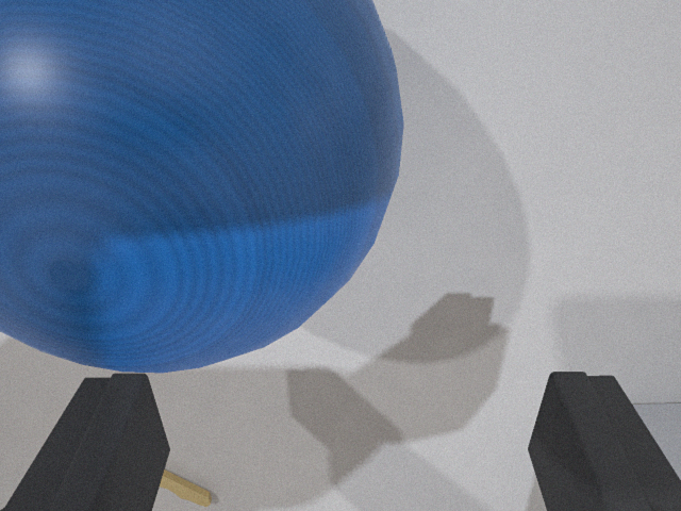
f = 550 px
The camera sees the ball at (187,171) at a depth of 4.8 cm.
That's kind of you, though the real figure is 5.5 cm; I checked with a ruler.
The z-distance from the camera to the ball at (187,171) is 5.5 cm.
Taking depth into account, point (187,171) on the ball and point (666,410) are 18.4 cm apart.
